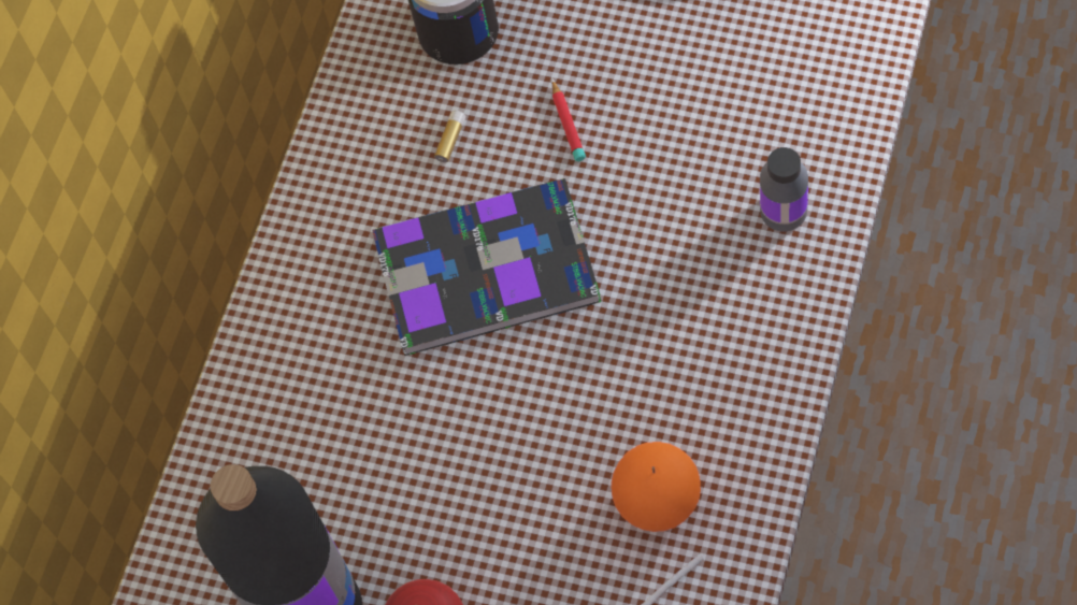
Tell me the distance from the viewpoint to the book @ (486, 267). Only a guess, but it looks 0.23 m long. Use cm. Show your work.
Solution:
Real span ≈ 18.2 cm
Edge pixels: (388, 292), (583, 240)
Span in the image = √((583 − 388)² + (292 − 240)²) = 202 px
Focal length ≈ 2220 px
Distance = focal length × real span ÷ span in the image = 2220 × 18.2 ÷ 202 = 200.0 cm
